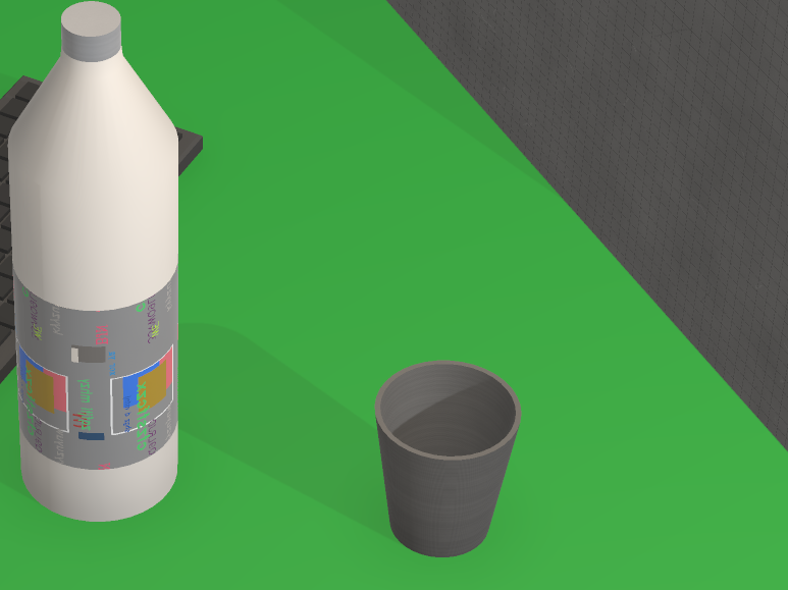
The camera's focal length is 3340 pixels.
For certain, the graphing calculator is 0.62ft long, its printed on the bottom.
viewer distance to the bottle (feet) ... 5.7
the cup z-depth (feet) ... 6
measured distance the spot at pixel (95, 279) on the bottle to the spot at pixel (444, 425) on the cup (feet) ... 0.8
